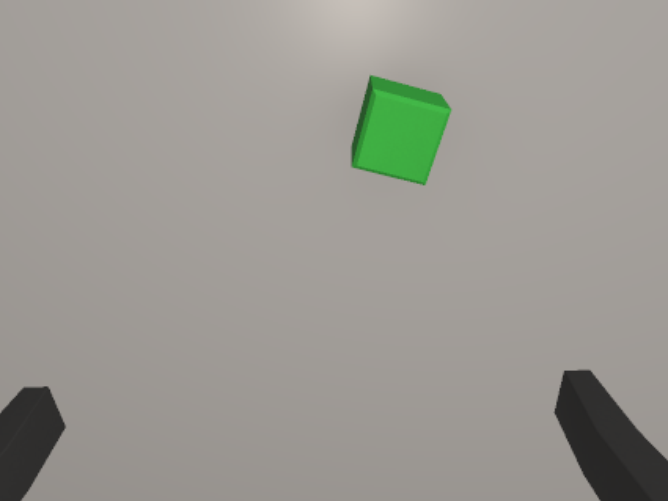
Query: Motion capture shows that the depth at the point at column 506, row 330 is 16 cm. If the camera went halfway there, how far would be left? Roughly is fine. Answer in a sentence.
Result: That comes to 8 cm.
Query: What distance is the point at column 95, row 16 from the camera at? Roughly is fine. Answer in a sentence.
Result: The camera sees the point at column 95, row 16 at a depth of 12 cm.
